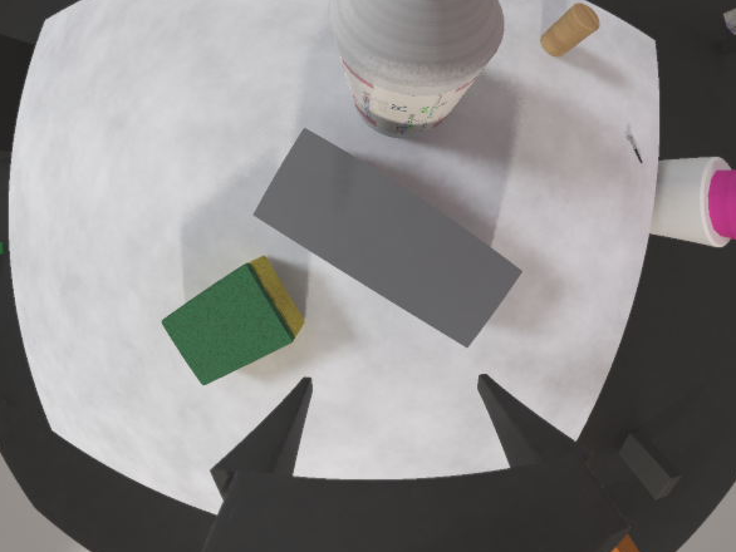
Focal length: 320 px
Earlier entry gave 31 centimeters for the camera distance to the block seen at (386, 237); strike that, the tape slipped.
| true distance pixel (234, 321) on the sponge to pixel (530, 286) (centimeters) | 21 |
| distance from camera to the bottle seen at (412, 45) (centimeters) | 8 |
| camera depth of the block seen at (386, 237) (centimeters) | 16 |
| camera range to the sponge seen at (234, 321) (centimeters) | 19 |
